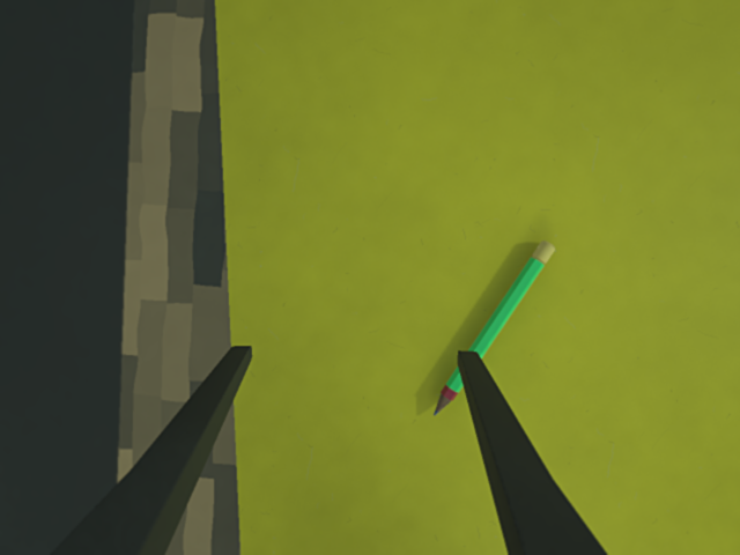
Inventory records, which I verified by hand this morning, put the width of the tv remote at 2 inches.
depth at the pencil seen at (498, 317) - 10 inches
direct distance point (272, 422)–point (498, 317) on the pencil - 5 inches
